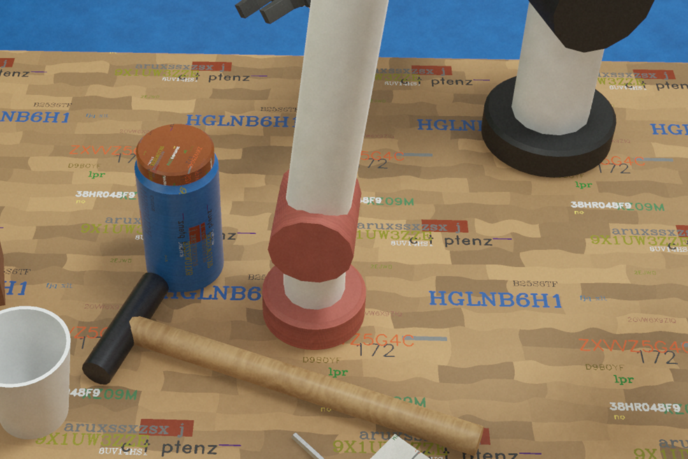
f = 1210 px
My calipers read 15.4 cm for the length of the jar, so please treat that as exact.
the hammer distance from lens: 99.9 cm
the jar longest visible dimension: 15.4 cm
